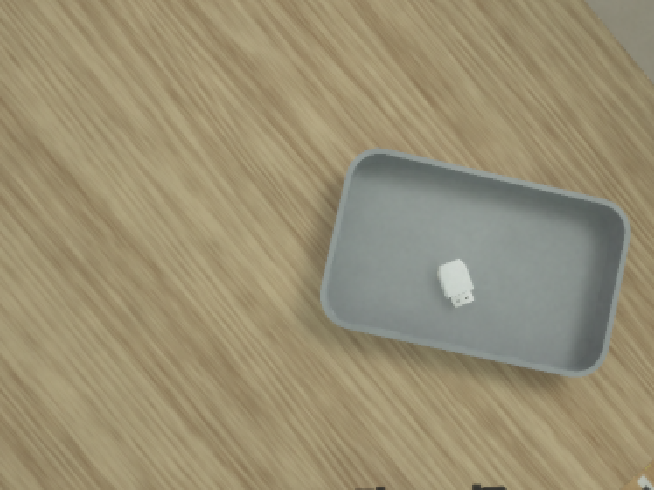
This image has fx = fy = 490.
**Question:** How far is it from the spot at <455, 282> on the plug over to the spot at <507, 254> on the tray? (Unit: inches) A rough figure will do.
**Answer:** 2 inches

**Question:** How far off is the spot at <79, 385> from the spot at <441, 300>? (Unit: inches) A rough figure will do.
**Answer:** 11 inches

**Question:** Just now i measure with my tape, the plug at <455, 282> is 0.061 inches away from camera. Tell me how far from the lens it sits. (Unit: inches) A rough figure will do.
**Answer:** Roughly 14 inches. The 0.061 inches figure must have the wrong number or unit.

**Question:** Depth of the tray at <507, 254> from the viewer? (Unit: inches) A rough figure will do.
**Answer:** 14 inches

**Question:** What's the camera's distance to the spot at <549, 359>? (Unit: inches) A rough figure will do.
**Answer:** 14 inches

